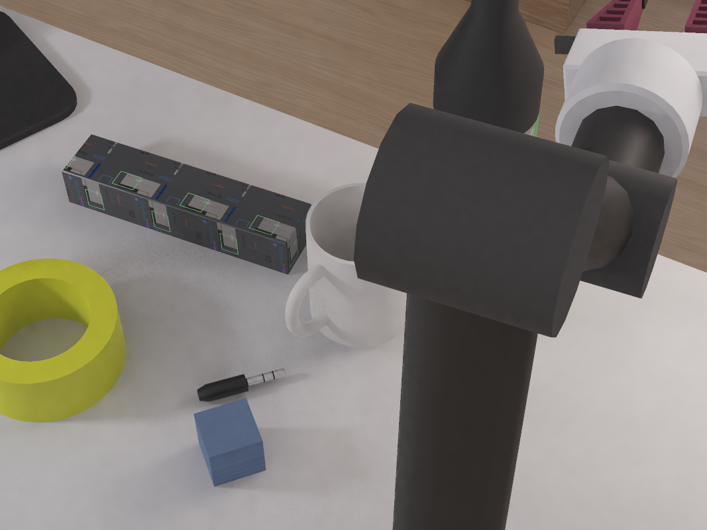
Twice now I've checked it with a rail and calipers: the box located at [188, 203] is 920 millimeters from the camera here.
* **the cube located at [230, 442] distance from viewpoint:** 798 millimeters
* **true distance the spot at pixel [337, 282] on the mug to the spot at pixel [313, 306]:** 49 millimeters
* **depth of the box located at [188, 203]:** 920 millimeters
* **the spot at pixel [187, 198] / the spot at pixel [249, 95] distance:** 1198 millimeters
